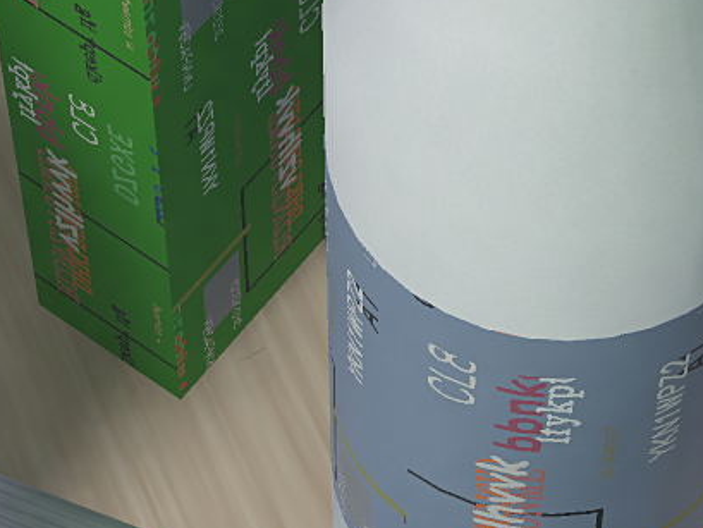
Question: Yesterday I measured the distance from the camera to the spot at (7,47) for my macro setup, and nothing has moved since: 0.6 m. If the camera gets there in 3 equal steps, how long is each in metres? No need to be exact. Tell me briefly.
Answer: Going by the figure you gave, it's 0.2 m.

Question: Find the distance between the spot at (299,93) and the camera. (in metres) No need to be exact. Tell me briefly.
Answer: The camera sees the spot at (299,93) at a depth of 0.63 m.

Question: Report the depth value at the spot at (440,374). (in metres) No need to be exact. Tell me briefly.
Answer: In camera coordinates, the spot at (440,374) has a depth of 0.53 m.

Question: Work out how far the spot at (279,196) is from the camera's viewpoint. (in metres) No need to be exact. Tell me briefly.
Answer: In camera coordinates, the spot at (279,196) has a depth of 0.65 m.

